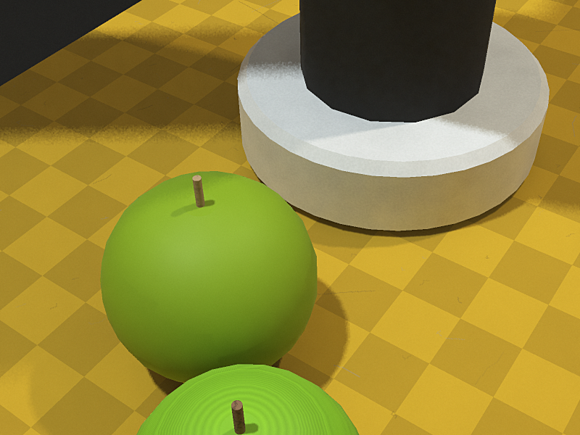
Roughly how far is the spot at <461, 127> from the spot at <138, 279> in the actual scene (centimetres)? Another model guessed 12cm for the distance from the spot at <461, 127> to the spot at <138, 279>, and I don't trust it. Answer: My estimate is 14 cm.
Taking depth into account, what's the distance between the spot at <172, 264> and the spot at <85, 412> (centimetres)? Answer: Straight line: 6.8 cm.
